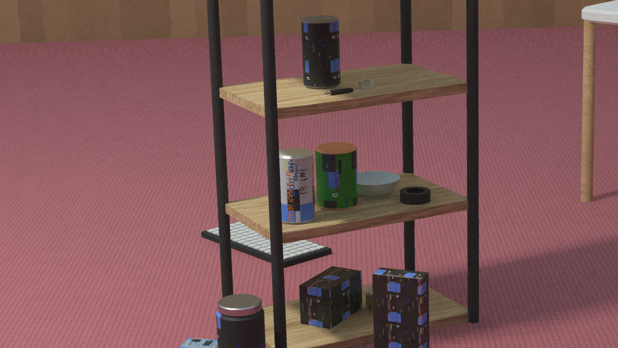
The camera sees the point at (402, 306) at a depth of 2.35 m.
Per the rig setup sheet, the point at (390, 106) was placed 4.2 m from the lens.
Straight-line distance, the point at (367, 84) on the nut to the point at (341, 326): 0.43 m.
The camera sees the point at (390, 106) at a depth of 4.2 m.
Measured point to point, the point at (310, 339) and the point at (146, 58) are 2.93 m apart.
